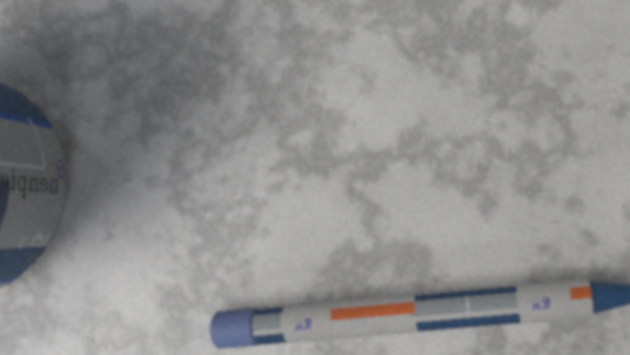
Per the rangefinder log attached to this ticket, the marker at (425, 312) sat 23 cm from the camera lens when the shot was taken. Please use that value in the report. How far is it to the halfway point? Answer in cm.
That comes to 11.5 cm.

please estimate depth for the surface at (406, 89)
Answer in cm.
24.7 cm.

